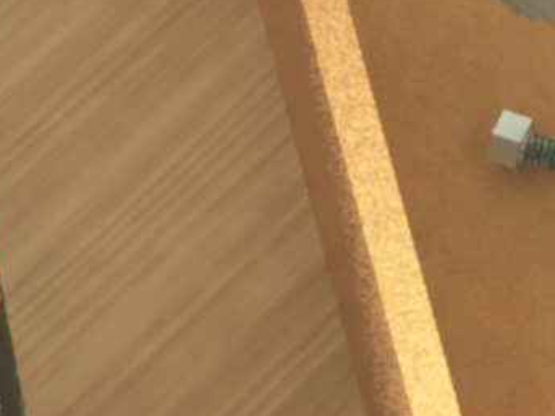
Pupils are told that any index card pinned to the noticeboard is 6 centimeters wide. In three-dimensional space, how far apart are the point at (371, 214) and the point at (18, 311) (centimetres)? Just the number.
10.3

